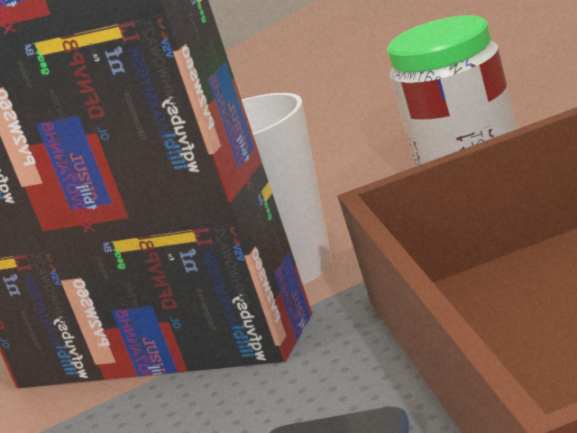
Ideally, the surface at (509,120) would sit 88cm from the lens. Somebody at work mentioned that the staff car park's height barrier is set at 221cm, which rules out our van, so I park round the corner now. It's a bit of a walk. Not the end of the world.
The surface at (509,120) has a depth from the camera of 85cm.
